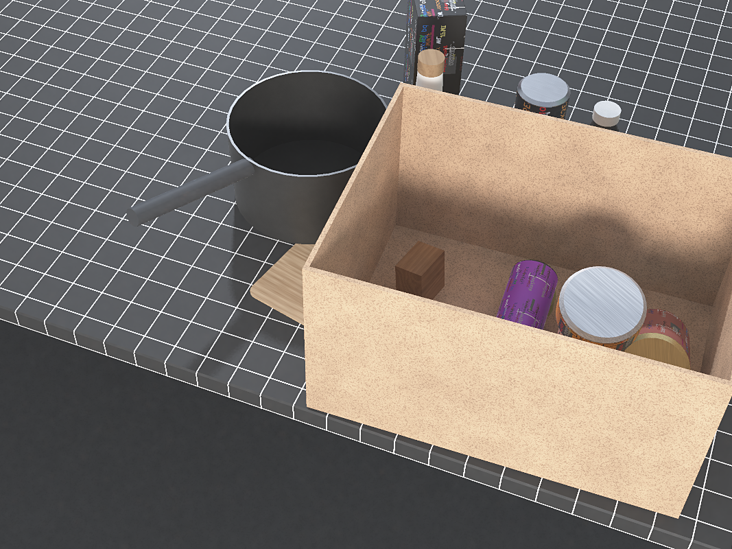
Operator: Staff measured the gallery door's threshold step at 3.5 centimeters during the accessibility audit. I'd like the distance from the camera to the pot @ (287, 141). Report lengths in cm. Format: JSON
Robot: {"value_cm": 150.5}
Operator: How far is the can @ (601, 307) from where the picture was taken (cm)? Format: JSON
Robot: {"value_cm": 110.2}
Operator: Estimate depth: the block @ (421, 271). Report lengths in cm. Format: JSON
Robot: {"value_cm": 125}
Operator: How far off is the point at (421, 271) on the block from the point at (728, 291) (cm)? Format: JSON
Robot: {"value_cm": 32.5}
